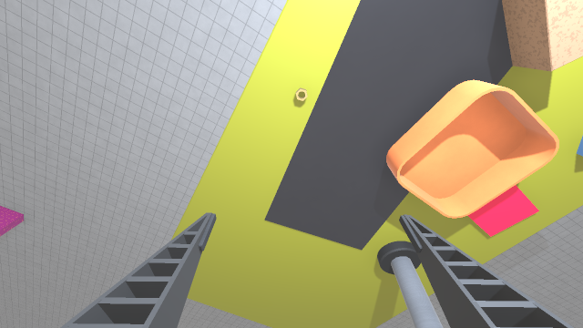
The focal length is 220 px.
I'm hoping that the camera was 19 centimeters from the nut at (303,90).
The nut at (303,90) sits 33 centimeters from the camera.
